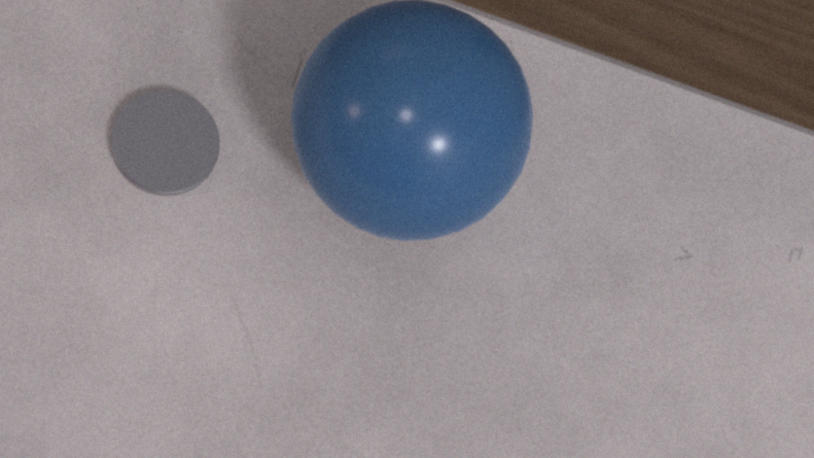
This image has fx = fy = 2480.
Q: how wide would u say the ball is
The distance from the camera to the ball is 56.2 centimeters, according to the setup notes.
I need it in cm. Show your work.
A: Distance from the camera = 56.2 cm (as stated)
Opposite edges: (311, 53), (511, 186)
Span in pixels = √((511 - 311)² + (186 - 53)²) = 240 px
Physical span = distance from the camera × span in pixels / focal length = 56.2 × 240 / 2480 = 5.4 cm
